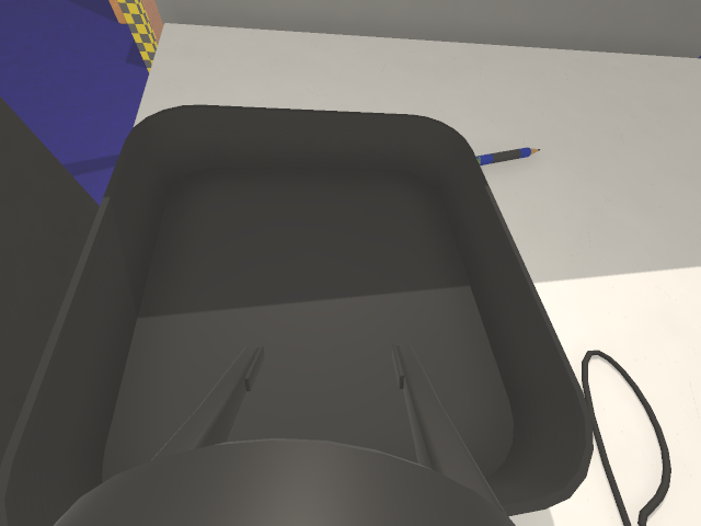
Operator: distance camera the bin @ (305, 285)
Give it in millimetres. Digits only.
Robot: 269
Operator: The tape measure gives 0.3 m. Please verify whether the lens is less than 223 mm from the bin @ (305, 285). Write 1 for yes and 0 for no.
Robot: 0
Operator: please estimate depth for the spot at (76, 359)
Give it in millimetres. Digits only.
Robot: 192
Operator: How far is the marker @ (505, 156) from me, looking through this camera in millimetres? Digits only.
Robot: 430
